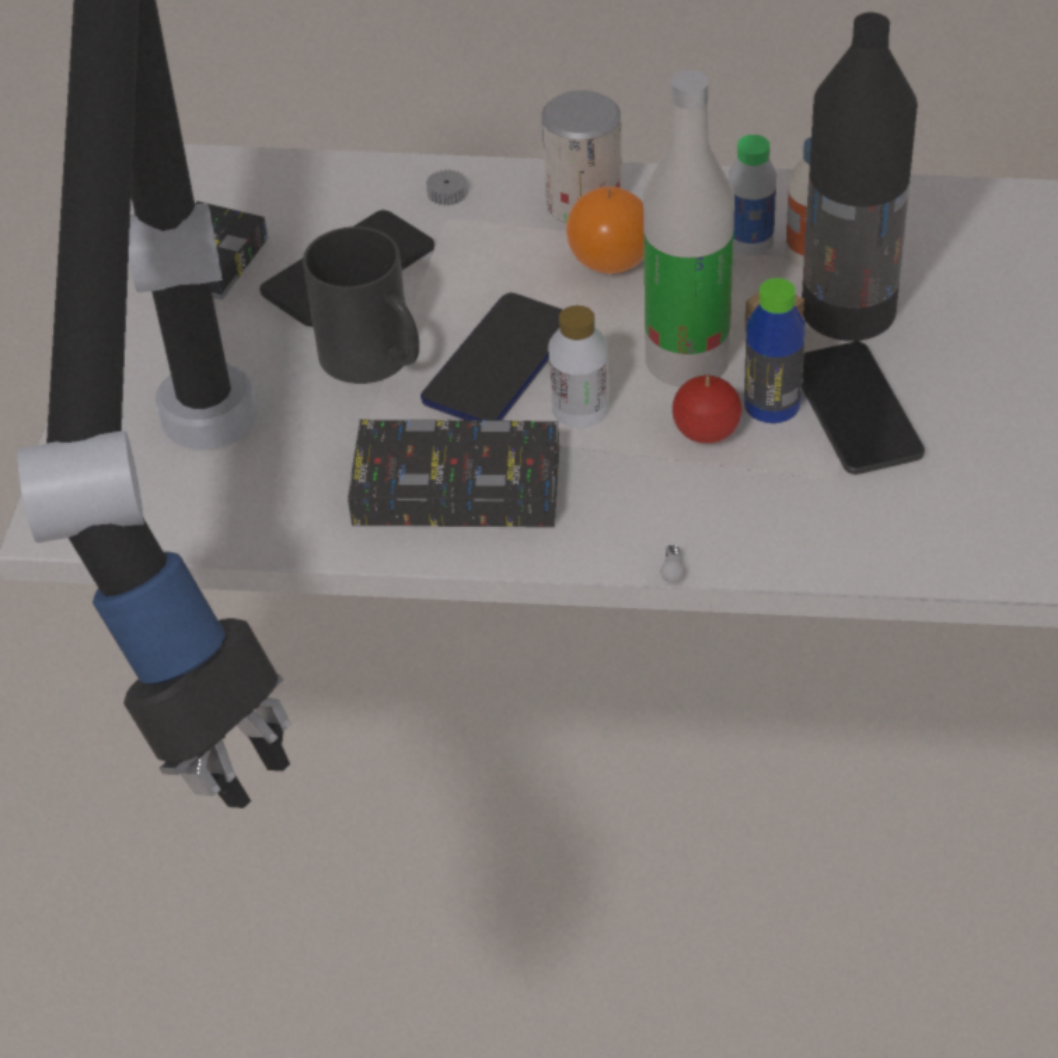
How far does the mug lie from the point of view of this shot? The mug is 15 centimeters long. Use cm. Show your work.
Actual size ≈ 15.0 cm (as stated)
Opposite edges: (348, 228), (374, 381)
Size in the image = √((374 − 348)² + (381 − 228)²) = 155 px
Focal length ≈ 2180 px
Distance = focal length × actual size / size in the image = 2180 × 15.0 / 155 = 211.0 cm
